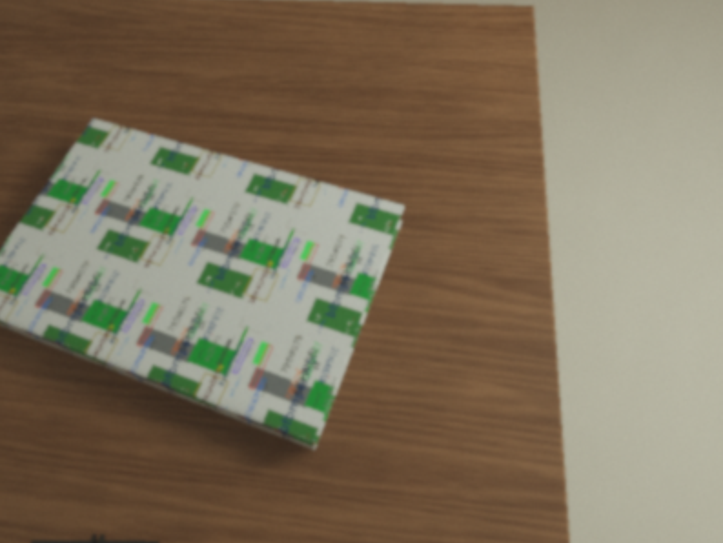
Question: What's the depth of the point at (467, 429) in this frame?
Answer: 34.7 centimeters

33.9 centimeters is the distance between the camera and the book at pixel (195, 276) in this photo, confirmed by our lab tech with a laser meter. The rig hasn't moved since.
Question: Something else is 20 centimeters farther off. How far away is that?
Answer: 53.9 centimeters

